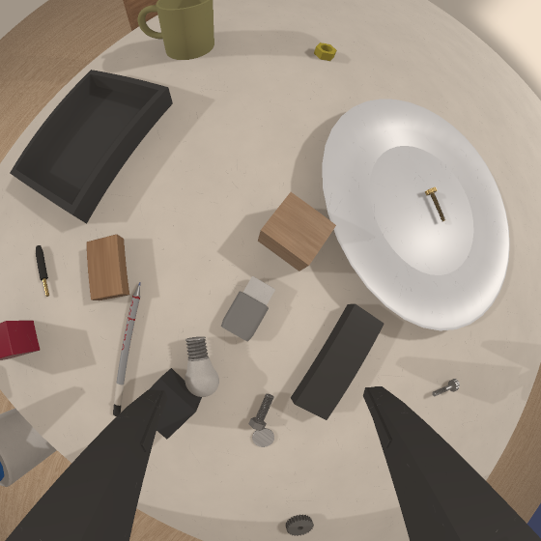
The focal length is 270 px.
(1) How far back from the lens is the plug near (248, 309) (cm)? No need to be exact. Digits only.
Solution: 21
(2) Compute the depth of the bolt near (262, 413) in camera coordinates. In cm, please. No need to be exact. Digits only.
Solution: 20
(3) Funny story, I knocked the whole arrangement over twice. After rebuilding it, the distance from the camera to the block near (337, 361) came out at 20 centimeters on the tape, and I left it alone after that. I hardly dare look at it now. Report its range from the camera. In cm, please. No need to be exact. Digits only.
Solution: 20
